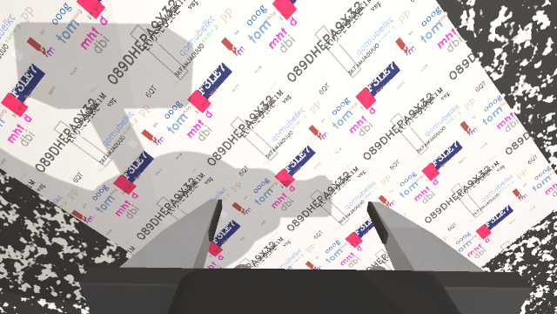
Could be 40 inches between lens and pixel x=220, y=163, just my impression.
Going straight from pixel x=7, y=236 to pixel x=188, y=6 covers 6 inches.
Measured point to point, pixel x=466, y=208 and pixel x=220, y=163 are 6 inches apart.
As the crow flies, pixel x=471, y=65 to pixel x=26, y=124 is 9 inches.
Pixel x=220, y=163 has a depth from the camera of 6 inches.
